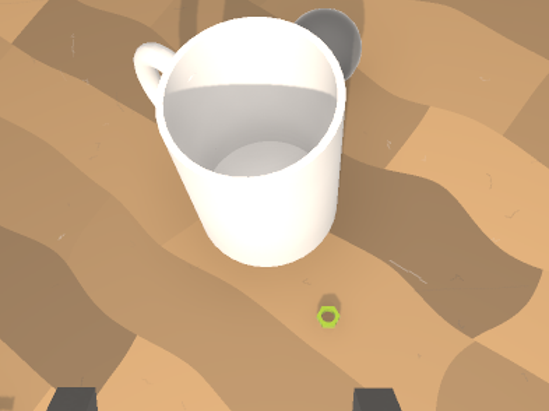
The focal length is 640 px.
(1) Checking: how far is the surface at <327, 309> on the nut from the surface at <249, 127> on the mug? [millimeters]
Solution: As the crow flies, the surface at <327, 309> on the nut to the surface at <249, 127> on the mug is 99 mm.
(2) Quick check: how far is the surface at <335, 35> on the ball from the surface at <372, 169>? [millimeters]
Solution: Between the surface at <335, 35> on the ball and the surface at <372, 169>, the distance is 68 mm.
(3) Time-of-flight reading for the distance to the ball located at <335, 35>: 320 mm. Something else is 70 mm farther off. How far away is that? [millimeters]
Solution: That would be 390 mm.
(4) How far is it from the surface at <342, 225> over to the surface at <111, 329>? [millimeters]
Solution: The direct distance between the surface at <342, 225> and the surface at <111, 329> works out to 127 mm.
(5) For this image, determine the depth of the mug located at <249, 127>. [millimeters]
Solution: The mug located at <249, 127> is at a depth of 324 mm.
